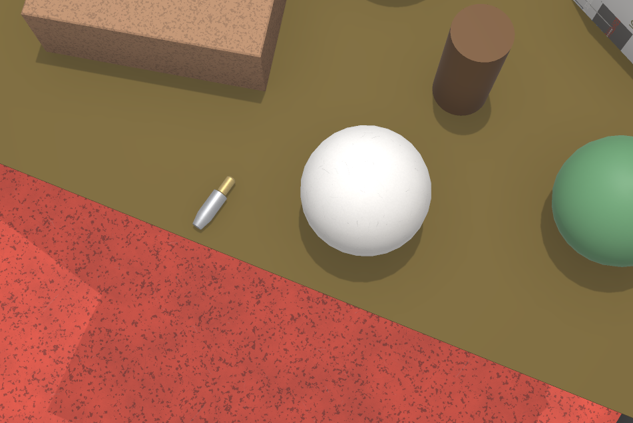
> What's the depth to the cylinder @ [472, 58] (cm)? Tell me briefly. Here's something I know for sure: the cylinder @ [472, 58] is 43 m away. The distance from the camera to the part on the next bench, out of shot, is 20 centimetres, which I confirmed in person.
Roughly 43 centimetres. The 43 m figure must have the wrong number or unit.
